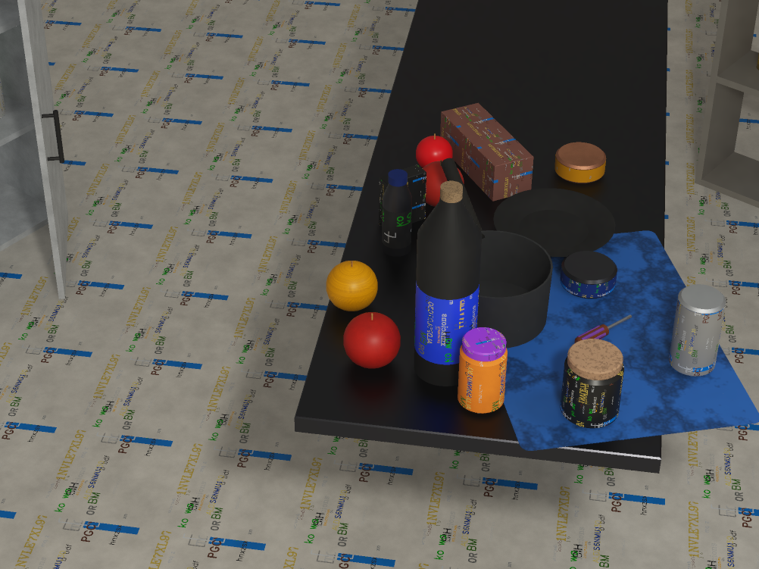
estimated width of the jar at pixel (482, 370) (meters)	0.06
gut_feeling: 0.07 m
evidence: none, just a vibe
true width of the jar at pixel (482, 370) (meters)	0.06
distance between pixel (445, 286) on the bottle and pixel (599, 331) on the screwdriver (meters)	0.3
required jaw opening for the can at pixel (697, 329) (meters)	0.06
